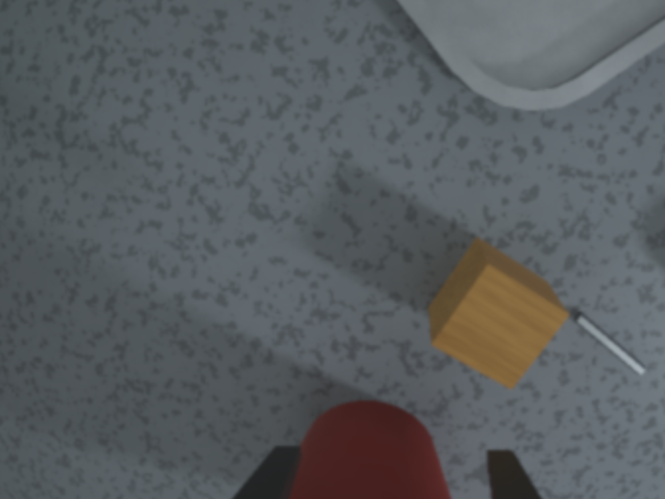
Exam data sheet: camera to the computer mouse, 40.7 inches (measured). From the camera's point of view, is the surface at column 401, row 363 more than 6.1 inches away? Yes.
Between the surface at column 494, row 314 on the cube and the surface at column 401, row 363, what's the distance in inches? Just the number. 2.4
